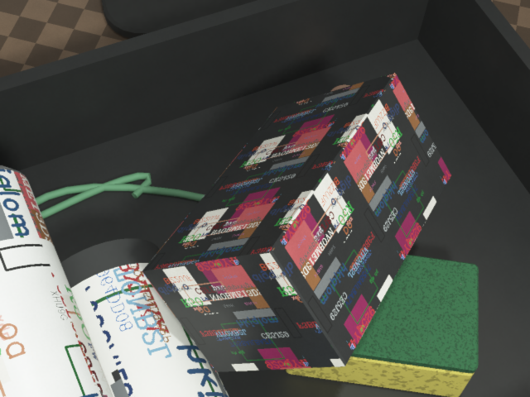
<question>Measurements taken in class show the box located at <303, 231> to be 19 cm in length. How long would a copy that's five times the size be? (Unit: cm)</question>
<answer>It works out to 95 cm.</answer>
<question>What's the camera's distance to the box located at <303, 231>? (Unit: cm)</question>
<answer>It's 46.5 cm away.</answer>
